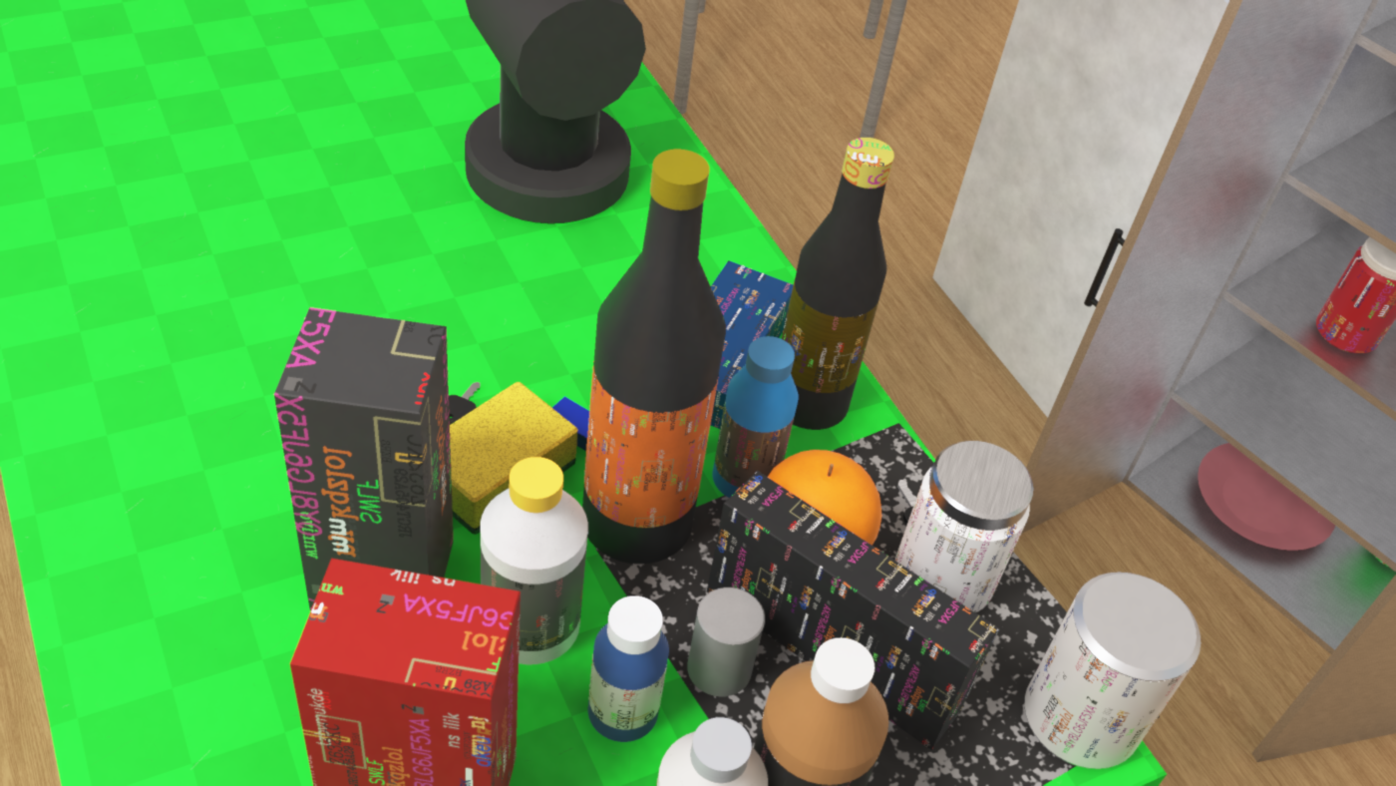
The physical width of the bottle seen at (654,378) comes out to 74mm.
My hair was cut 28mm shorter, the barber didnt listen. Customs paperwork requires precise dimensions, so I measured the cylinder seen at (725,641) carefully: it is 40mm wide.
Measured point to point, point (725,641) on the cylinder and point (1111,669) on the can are 224mm apart.
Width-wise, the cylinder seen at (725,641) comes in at 40mm.
